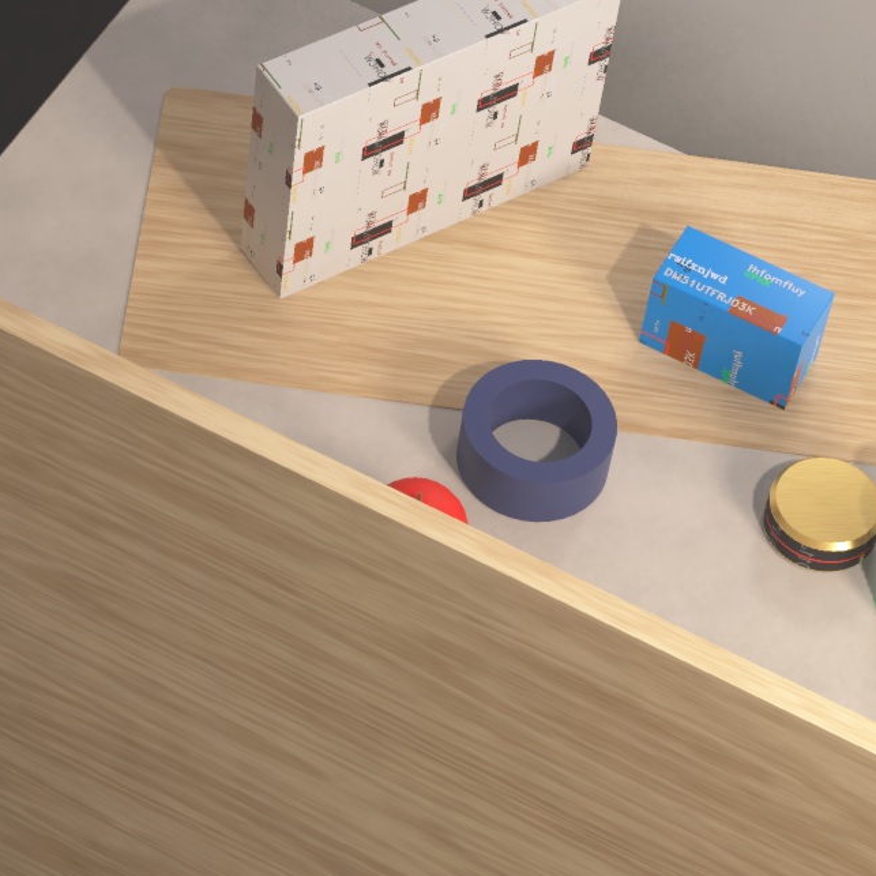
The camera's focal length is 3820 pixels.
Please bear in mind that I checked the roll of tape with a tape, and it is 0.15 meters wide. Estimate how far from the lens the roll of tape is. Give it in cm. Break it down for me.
Actual size: about 15.0 cm (given)
Opposite edges: (461, 425), (611, 455)
Size in the image = sqrt((611 - 461)^2 + (455 - 425)^2) = 153 px
Depth = focal length * actual size / size in the image = 3820 * 15.0 / 153 = 374.5 cm
